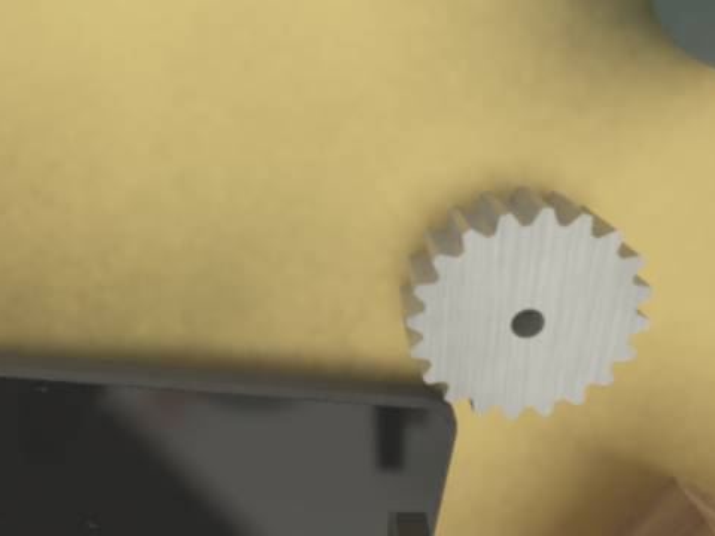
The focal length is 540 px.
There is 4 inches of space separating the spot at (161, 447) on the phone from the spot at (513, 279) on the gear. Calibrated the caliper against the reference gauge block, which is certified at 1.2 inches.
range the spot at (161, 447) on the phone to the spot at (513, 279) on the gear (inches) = 4
